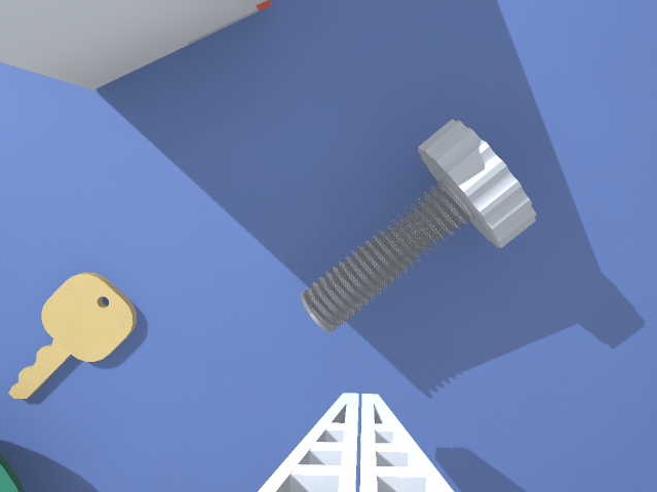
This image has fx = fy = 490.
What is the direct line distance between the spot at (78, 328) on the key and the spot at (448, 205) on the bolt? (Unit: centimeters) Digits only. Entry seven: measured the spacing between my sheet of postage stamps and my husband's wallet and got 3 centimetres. 13.1
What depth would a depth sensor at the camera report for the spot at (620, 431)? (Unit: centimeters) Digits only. 16.8
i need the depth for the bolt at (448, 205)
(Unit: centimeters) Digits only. 13.7
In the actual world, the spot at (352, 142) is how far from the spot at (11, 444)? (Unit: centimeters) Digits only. 16.3
